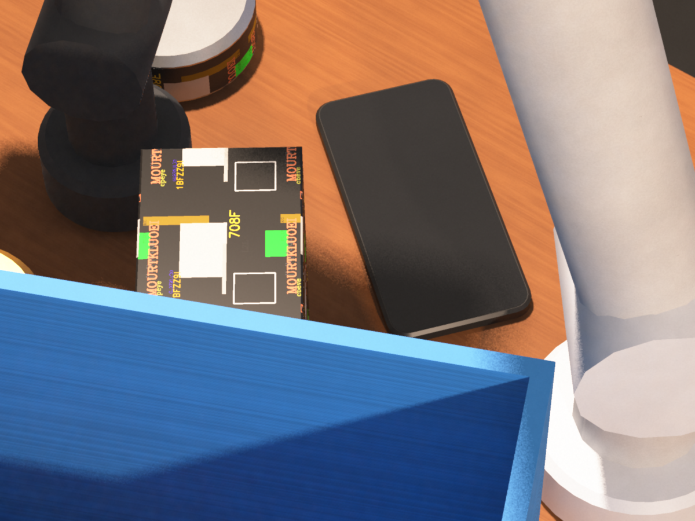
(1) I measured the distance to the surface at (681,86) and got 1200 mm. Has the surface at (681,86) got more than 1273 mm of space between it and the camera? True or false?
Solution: false
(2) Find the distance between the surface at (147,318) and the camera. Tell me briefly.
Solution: The depth is 877 mm.
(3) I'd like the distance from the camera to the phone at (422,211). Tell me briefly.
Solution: The depth is 1150 mm.
